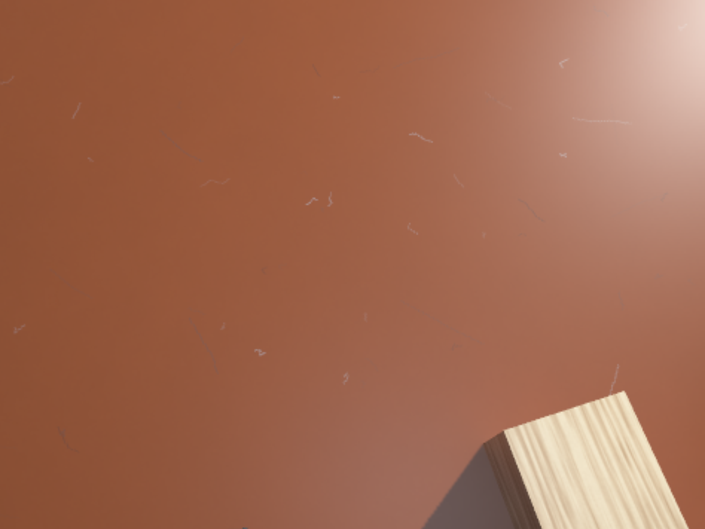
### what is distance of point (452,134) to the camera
Maybe 0.232 m.

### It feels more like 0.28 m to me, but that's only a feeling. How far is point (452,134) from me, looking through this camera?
About 0.232 m.

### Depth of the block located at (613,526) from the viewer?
Looks like 0.148 m.

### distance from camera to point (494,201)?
Maybe 0.221 m.

